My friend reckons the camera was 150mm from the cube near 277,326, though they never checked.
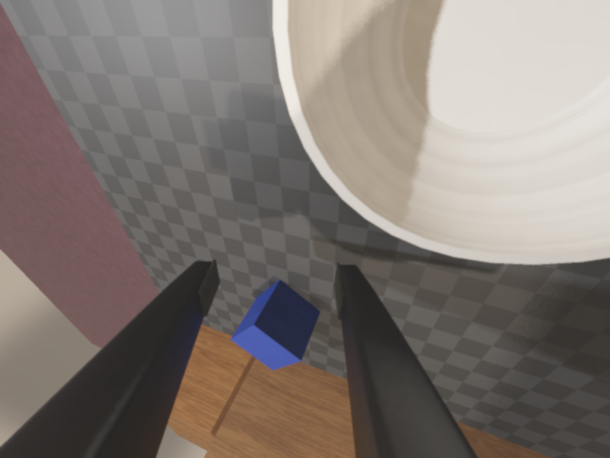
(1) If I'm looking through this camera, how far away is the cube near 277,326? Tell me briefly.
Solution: Maybe 139mm.
